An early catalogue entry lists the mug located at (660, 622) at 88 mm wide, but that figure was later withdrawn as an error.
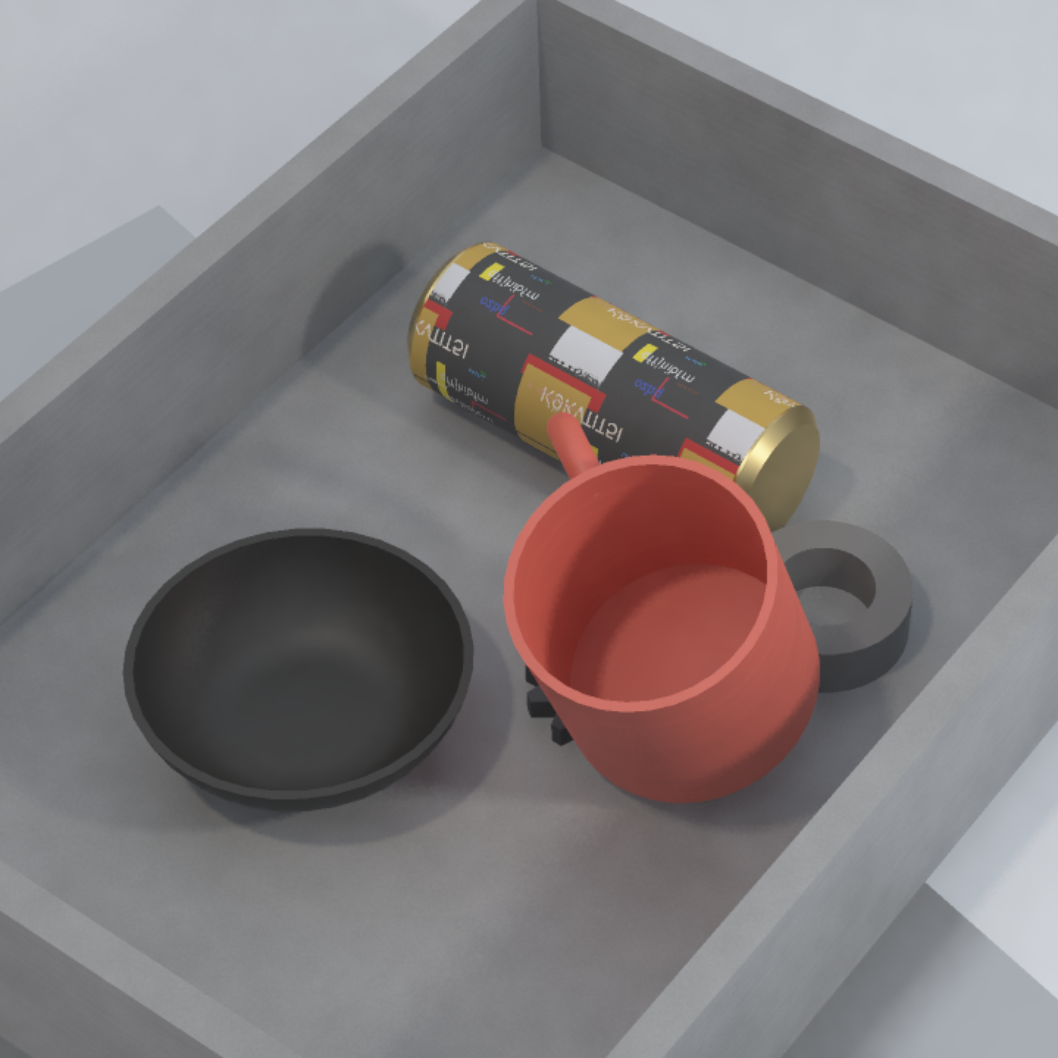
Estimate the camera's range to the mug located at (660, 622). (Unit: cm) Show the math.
Physical span ~ 10.0 cm
Edges: (505, 576), (819, 666)
Apparent span = sqrt((819 - 505)**2 + (666 - 576)**2) = 327 px
Focal length ~ 3340 px
Depth = focal length * physical span / apparent span = 3340 * 10.0 / 327 = 102.1 cm
